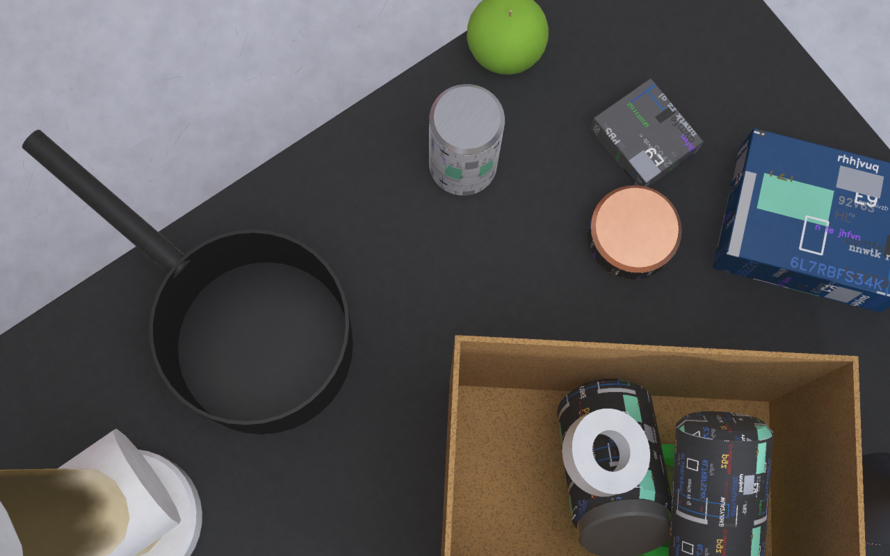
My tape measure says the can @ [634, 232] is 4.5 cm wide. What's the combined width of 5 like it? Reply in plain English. Going by the figure you gave, it's 22.5 cm.
